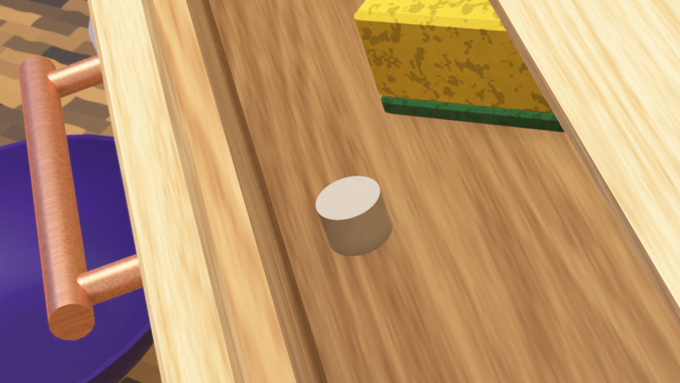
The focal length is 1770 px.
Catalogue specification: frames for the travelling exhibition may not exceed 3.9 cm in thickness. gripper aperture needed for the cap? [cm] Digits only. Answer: 1.9
